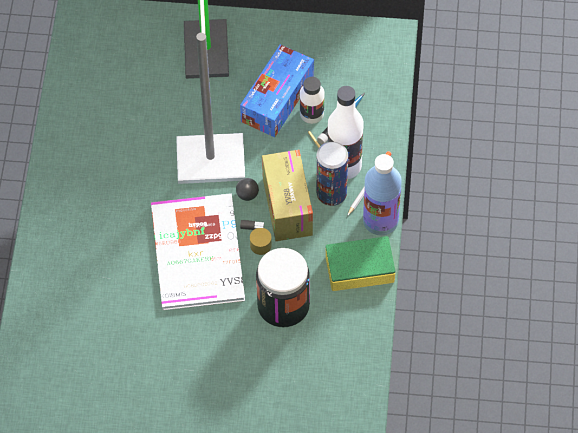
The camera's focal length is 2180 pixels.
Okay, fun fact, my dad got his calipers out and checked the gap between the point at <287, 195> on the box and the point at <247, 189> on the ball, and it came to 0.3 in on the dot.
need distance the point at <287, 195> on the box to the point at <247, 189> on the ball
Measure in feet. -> It looks closer to 0.3 feet, so I'd double-check that 0.3 in.
